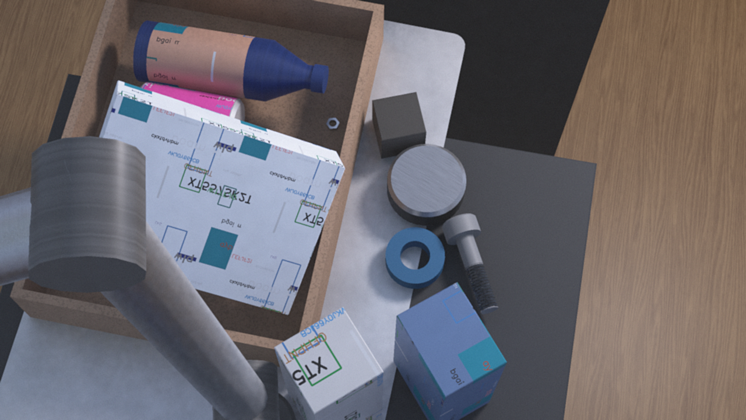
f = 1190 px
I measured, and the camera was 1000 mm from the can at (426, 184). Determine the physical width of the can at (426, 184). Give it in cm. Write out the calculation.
Distance from the camera ~ 100.0 cm, as given
Opposite edges: (387, 184), (465, 184)
Span in pixels = 465 - 387 = 78 px
Real span = distance from the camera * span in pixels / focal length = 100.0 * 78 / 1190 = 6.6 cm
